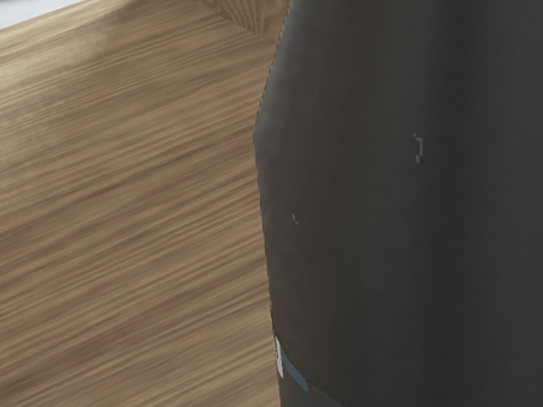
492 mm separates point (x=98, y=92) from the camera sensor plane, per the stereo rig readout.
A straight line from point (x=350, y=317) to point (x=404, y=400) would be 10 mm long.
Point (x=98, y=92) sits 492 mm from the camera.
